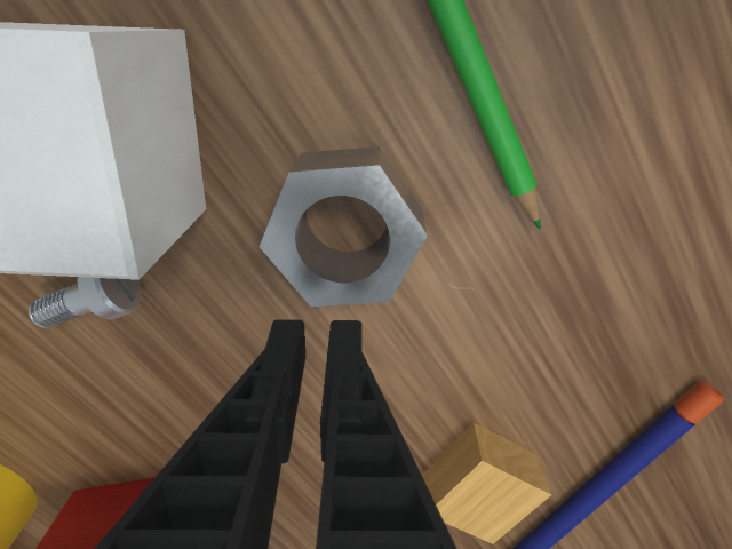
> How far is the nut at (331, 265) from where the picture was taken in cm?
14 cm
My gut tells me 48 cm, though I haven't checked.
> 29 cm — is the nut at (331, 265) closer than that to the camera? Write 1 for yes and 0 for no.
1
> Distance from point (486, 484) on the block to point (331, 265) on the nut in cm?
10 cm
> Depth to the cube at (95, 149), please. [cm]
9 cm
